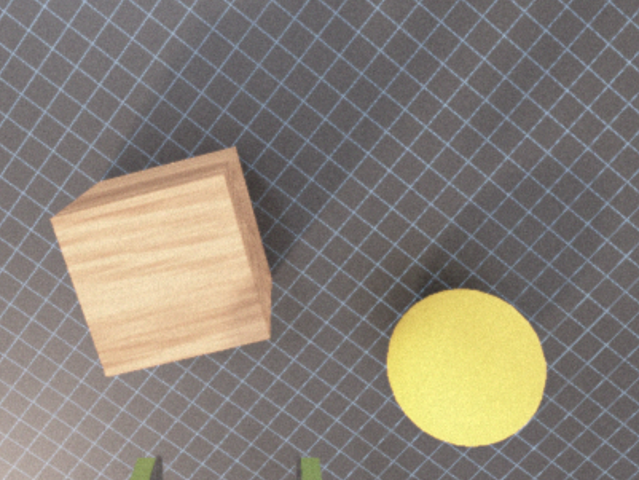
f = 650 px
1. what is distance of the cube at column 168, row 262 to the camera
I'd say 6 inches.
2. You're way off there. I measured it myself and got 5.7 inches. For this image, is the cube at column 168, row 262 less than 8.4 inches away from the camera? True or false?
True
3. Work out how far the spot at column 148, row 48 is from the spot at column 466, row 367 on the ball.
It comes to 4.5 inches.
